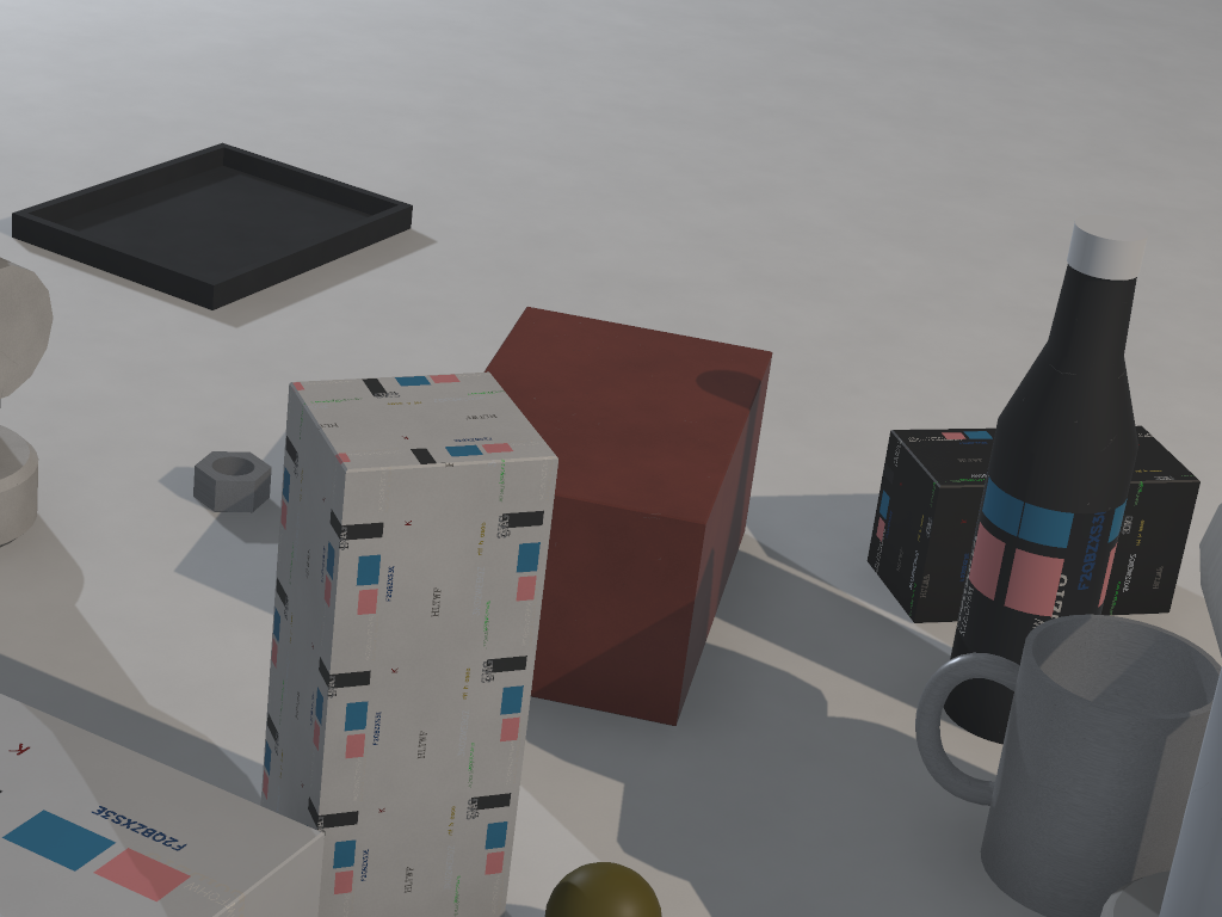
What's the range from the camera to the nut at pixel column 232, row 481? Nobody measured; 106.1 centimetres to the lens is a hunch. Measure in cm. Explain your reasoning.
Real size ≈ 3.7 cm
Edges: (193, 481), (270, 481)
Size in the image = 270 - 193 = 77 px
Focal length ≈ 2540 px
Distance from the camera = focal length · real size / size in the image = 2540 · 3.7 / 77 = 122.1 cm
